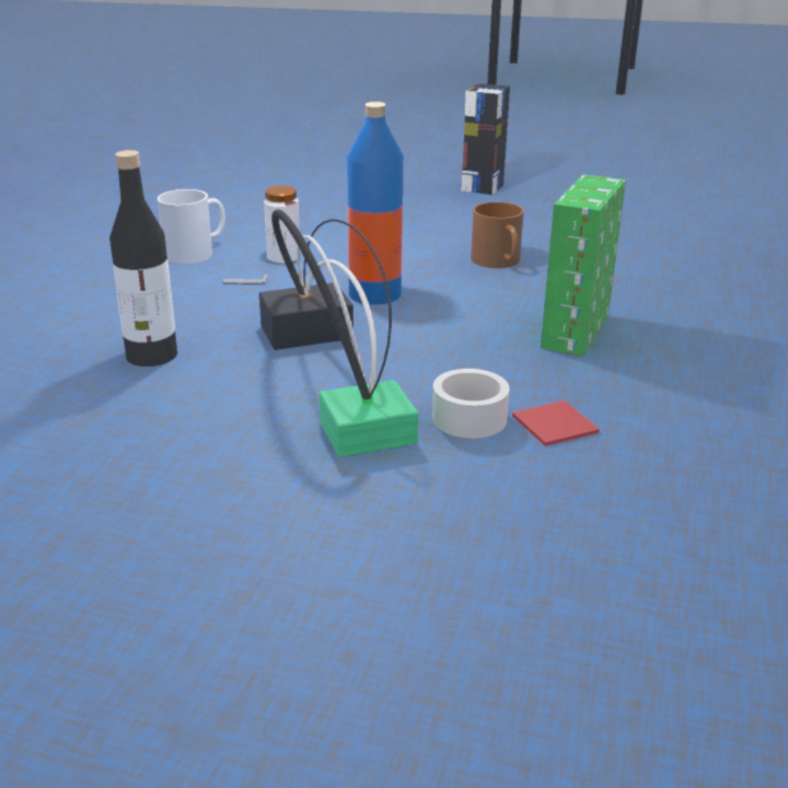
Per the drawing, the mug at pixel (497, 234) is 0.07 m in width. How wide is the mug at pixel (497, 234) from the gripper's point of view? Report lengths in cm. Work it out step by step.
True span = 7.0 cm (as stated)
So the width is 7.0 cm.
